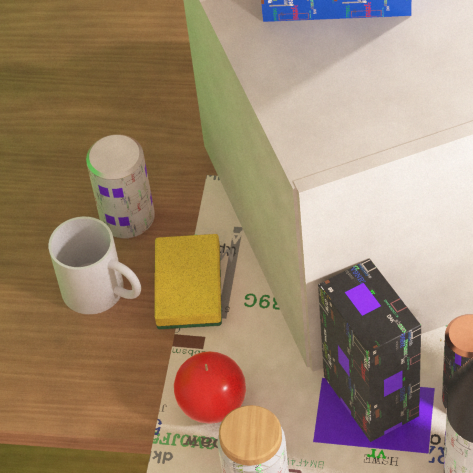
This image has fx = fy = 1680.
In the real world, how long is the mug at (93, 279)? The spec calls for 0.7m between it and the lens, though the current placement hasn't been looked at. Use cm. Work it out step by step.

Depth ≈ 193.1 cm
Edges: (70, 219), (109, 308)
Size in the image = √((109 − 70)² + (308 − 219)²) = 97 px
Physical size = depth × size in the image / focal length = 193.1 × 97 / 1680 = 11.1 cm
